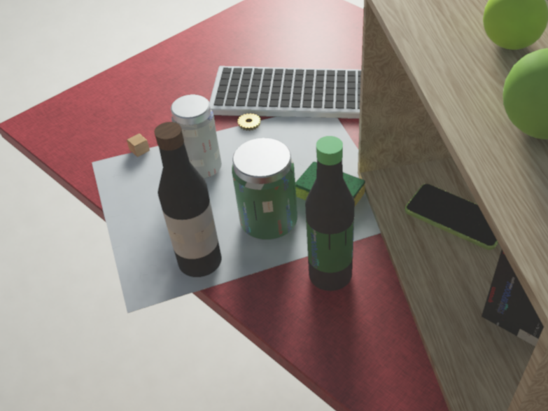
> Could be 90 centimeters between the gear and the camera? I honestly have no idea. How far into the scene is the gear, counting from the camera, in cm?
Roughly 106.9 centimeters from the viewpoint.
